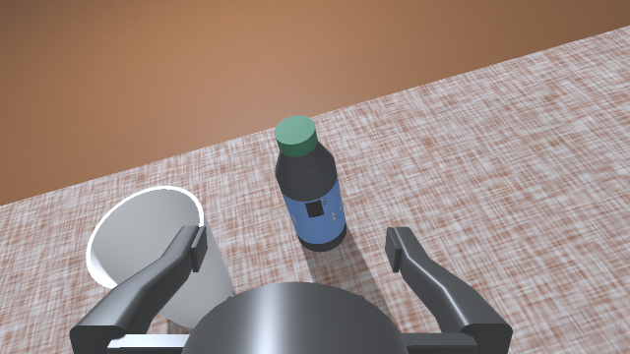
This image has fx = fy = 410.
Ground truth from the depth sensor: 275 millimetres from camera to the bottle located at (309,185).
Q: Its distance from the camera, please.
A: From what you told me, 275 millimetres.
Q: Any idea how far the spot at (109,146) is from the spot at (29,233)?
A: 1248 millimetres
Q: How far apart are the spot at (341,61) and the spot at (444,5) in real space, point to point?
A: Straight line: 568 millimetres.
